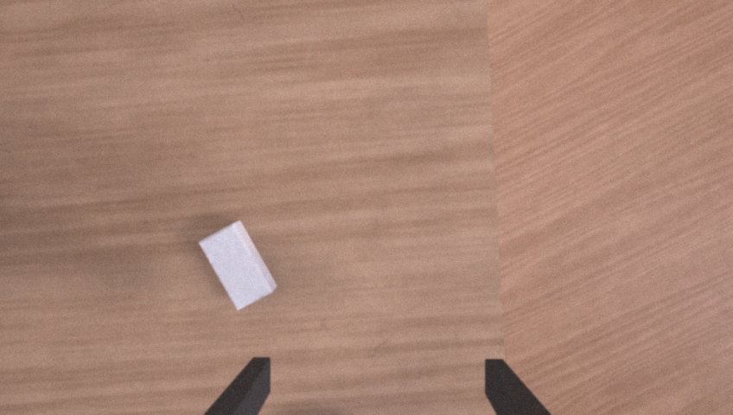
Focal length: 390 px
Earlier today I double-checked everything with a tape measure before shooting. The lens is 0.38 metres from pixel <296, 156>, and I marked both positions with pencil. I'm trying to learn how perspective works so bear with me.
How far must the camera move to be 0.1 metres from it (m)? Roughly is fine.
0.28 metres
